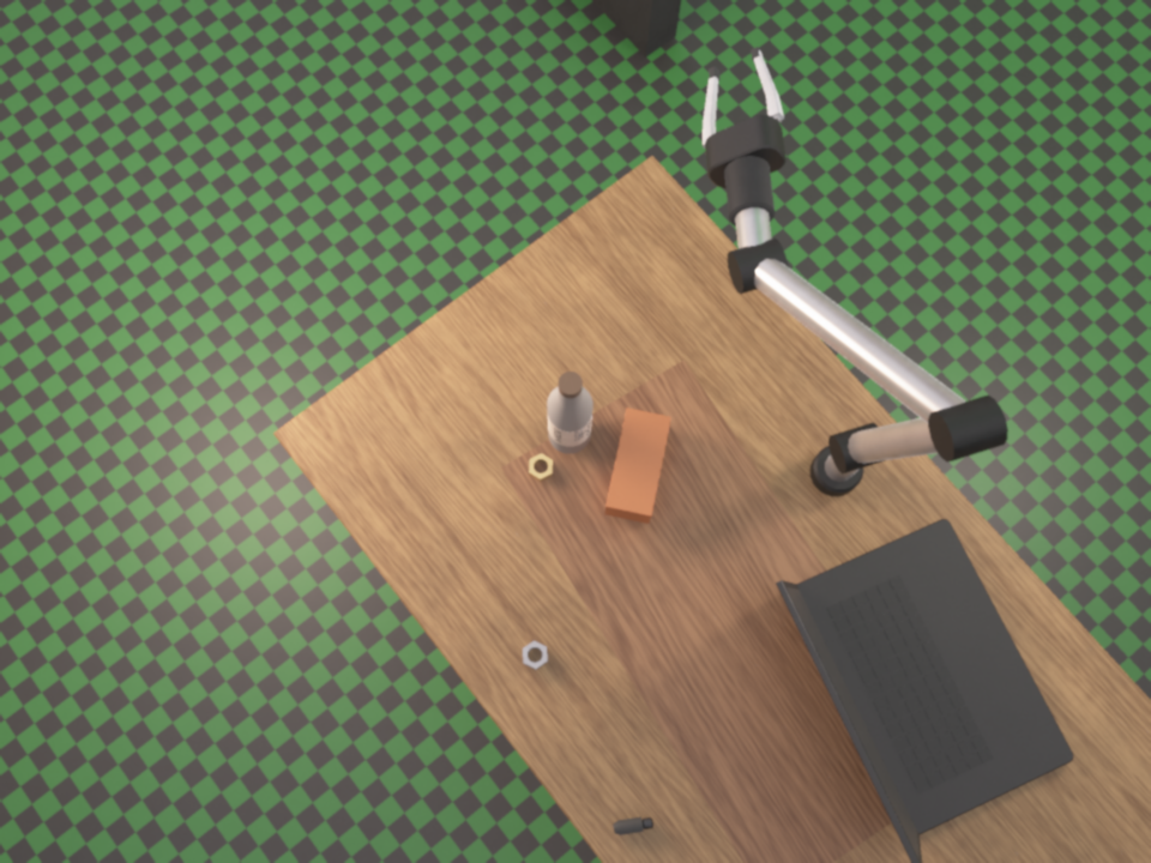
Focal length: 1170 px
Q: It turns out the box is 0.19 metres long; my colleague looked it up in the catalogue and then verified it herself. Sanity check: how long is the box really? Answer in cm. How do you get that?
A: Actual size ≈ 19.0 cm (given)
Answer: 19.0 cm
